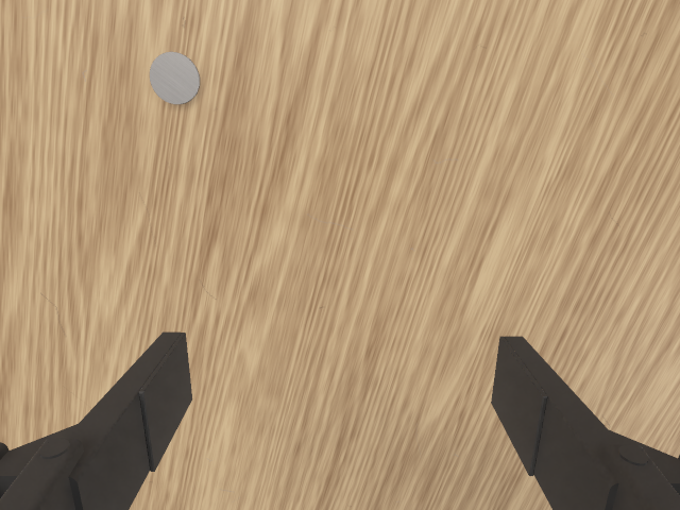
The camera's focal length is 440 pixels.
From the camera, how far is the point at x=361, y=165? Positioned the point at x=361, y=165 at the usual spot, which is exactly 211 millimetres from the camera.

211 millimetres

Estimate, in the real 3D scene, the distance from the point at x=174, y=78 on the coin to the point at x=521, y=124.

158 millimetres

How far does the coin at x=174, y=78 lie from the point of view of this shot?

195 millimetres

